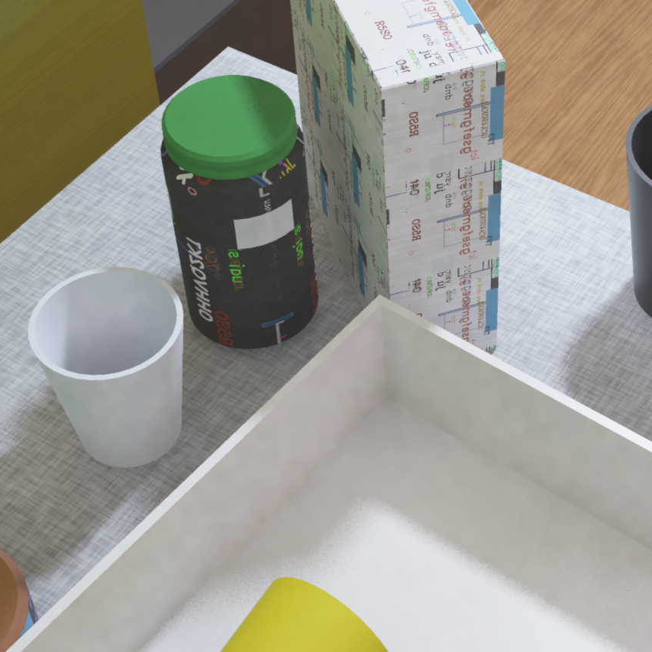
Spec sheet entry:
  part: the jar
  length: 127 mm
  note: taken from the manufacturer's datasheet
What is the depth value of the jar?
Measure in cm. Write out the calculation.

Actual size = 12.7 cm (given)
Edges: (224, 76), (254, 348)
Apparent size = sqrt((254 - 224)^2 + (348 - 76)^2) = 274 px
Focal length ≈ 1580 px
Distance from the camera = focal length * actual size / apparent size = 1580 * 12.7 / 274 = 73.2 cm
